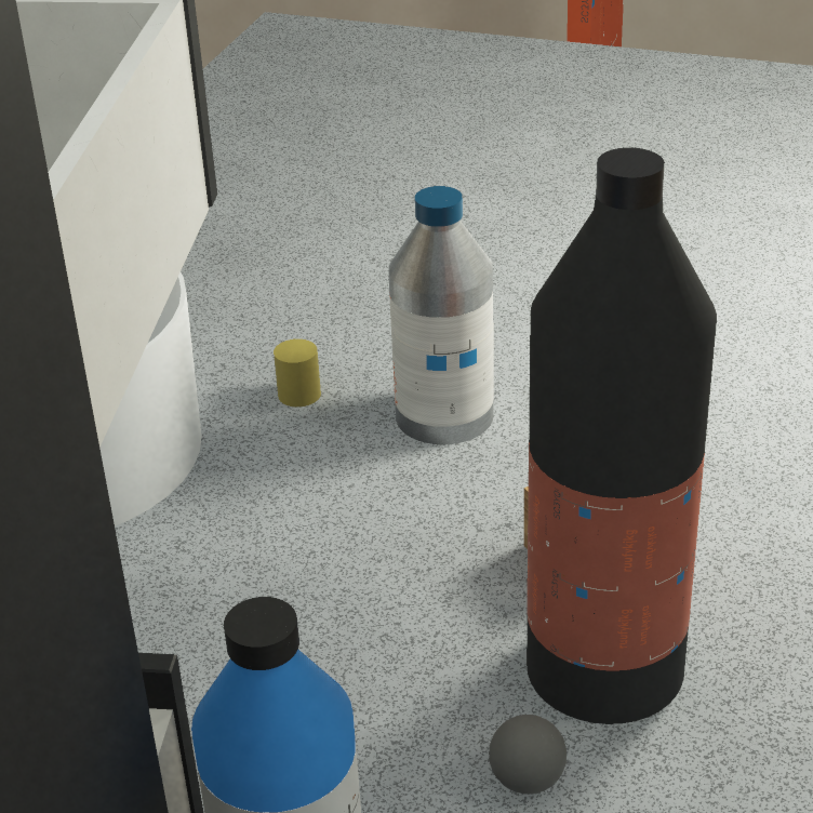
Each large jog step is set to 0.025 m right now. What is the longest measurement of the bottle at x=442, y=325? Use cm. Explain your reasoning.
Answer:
Distance ~ 101.5 cm
Endpoints: (439, 186), (442, 443)
Apparent span = sqrt((442 - 439)**2 + (443 - 186)**2) = 257 px
Focal length ~ 1570 px
Actual span = distance * apparent span / focal length = 101.5 * 257 / 1570 = 16.6 cm
